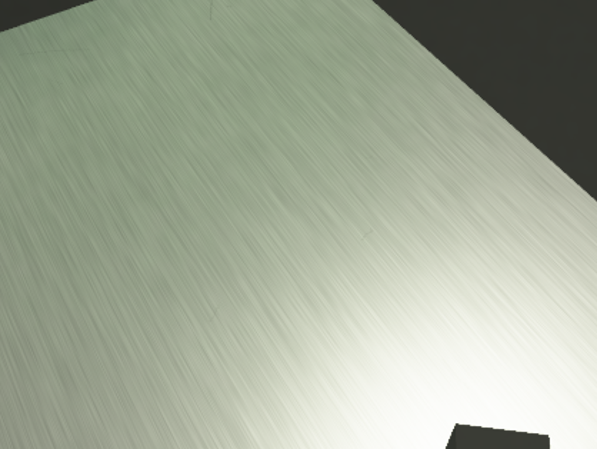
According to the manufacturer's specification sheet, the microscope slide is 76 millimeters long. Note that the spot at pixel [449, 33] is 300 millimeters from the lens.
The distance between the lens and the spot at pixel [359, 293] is 227 millimeters.
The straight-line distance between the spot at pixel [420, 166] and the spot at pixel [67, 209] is 114 millimeters.
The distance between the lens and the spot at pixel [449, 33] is 300 millimeters.
